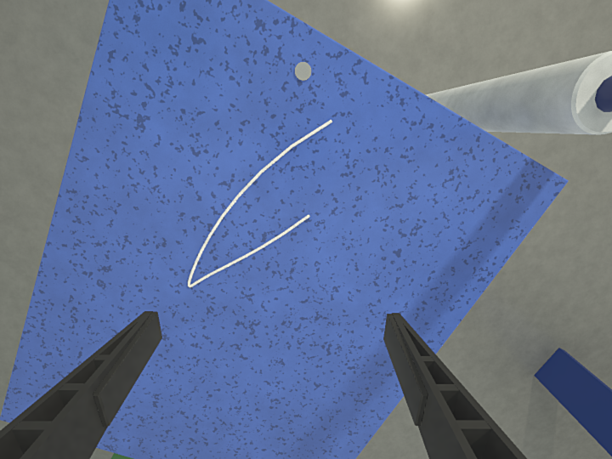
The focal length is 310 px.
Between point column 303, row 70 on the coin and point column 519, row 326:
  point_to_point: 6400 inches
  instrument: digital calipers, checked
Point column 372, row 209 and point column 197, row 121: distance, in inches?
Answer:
9.5 inches.
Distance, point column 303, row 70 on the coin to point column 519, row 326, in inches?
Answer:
It looks closer to 73 inches, so I'd double-check that 6400 inches.
